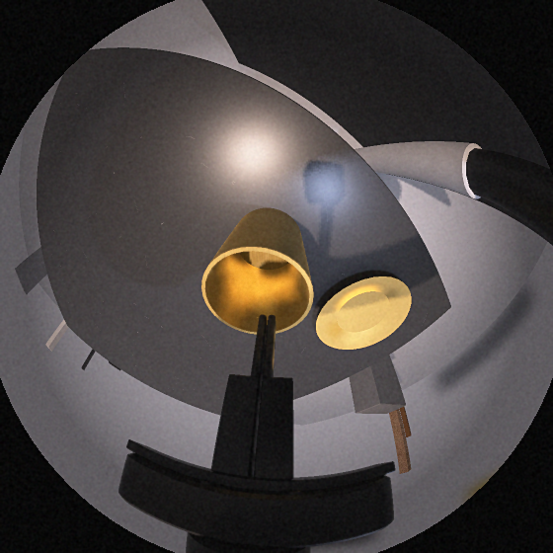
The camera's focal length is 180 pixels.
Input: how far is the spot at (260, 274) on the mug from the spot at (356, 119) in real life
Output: 0.843 m
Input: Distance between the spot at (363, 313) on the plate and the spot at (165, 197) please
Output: 0.358 m
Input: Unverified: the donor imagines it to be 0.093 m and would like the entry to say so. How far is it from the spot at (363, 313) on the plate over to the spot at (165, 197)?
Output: 0.358 m
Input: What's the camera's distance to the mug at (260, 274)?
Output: 0.239 m
